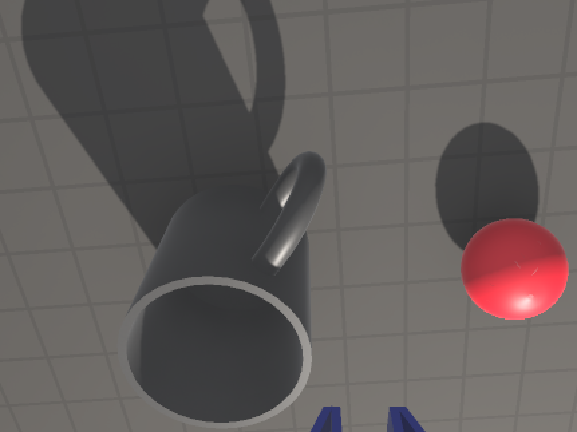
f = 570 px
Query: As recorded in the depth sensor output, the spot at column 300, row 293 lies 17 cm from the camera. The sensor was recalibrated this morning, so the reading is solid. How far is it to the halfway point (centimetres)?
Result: 8.5 centimetres.
